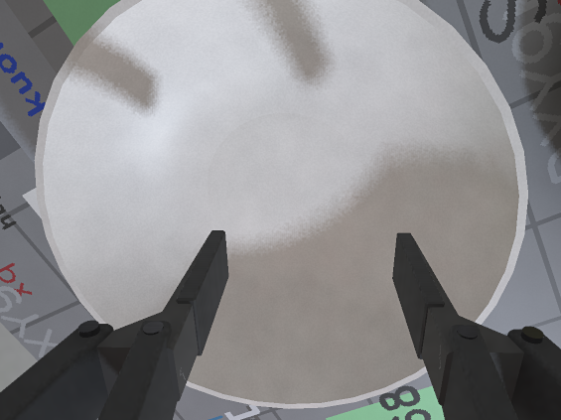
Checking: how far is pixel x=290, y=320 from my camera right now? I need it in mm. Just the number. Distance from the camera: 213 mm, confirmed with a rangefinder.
213
